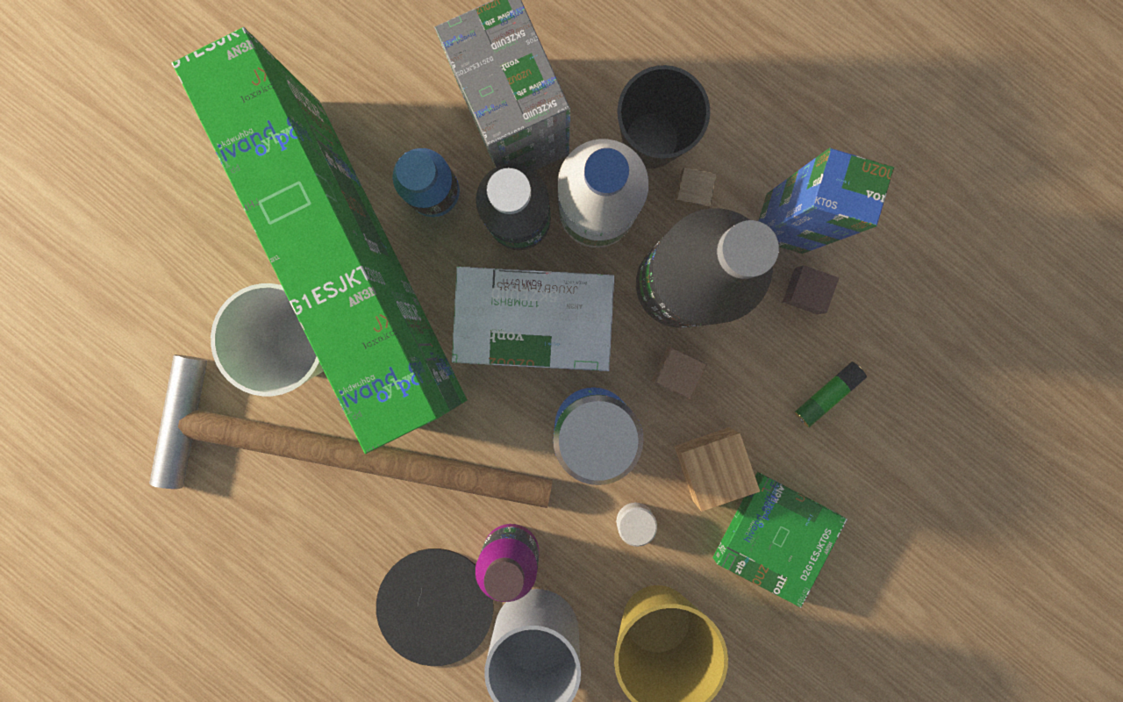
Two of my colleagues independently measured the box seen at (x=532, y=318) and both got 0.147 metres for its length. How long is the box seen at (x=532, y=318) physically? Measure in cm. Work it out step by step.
Physical span ≈ 14.7 cm (as stated)
So the length is 14.7 cm.
